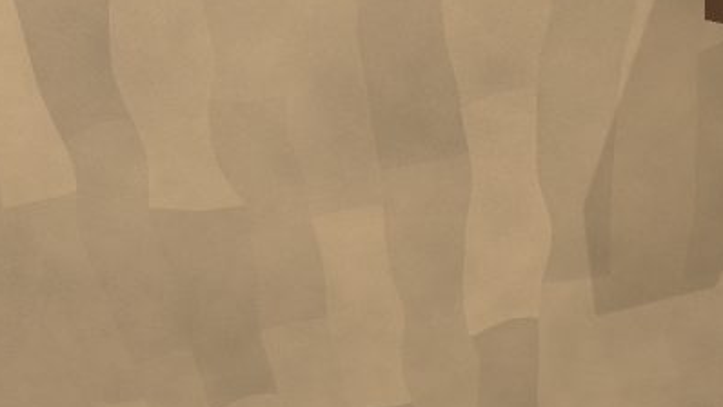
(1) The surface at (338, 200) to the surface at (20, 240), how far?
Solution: 97 mm
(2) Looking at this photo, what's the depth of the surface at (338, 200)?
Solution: 198 mm
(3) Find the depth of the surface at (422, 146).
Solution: 194 mm
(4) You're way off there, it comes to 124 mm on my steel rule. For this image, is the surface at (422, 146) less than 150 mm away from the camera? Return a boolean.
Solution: true
